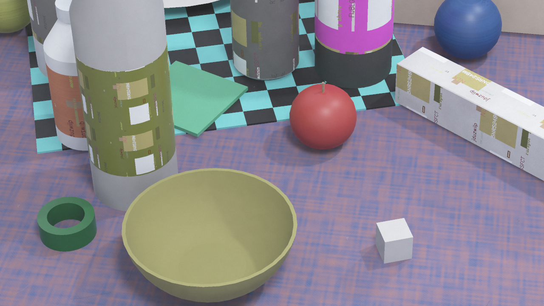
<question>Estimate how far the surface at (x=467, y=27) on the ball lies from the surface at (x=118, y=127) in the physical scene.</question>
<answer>About 0.377m.</answer>
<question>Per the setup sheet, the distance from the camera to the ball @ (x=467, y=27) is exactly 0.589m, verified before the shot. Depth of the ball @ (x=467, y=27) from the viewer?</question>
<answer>0.589m, as you mentioned.</answer>
